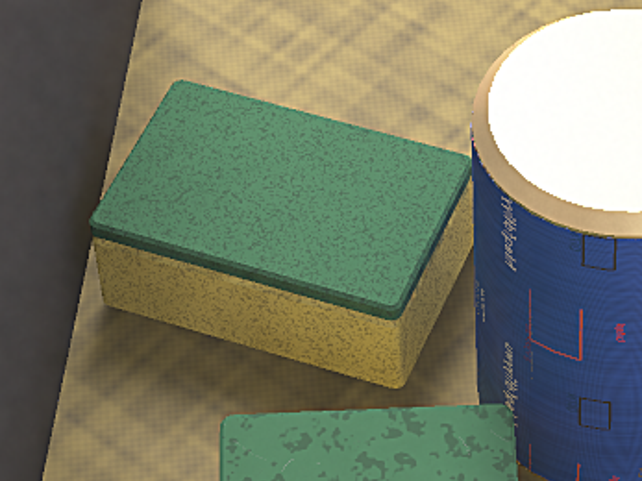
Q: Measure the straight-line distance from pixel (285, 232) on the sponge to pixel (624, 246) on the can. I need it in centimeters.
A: Close to 12.6 centimeters.
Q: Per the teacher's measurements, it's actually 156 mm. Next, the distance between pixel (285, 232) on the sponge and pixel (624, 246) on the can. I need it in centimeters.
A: I'll go with the given 15.6 centimeters.
